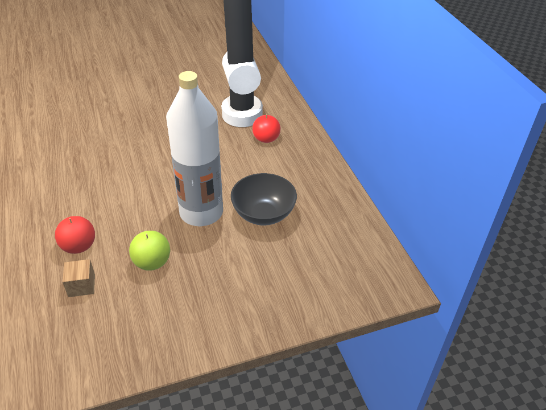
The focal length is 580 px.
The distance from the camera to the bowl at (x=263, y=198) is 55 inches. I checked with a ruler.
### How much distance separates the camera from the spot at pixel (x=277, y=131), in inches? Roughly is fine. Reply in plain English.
60 inches.

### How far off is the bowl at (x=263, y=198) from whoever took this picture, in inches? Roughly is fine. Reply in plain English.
According to the information above, 55 inches.

